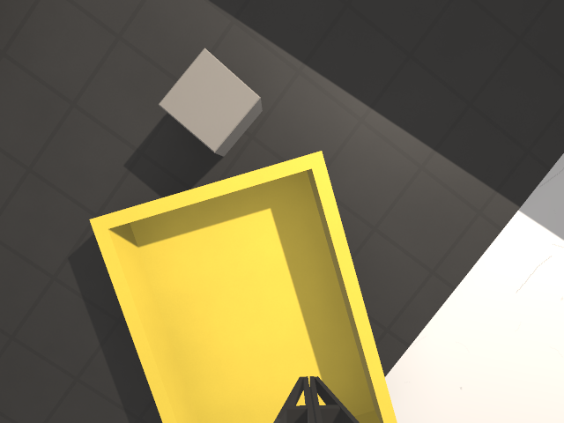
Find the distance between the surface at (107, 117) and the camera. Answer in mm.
Approx. 187 mm
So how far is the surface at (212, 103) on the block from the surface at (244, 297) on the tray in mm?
Approx. 107 mm
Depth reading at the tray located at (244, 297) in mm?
Approx. 196 mm
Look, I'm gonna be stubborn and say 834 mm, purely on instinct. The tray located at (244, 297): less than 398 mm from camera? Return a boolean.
True
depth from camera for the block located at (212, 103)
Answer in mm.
Approx. 156 mm
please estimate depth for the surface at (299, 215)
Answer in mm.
Approx. 192 mm
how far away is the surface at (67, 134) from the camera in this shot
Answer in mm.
Approx. 187 mm
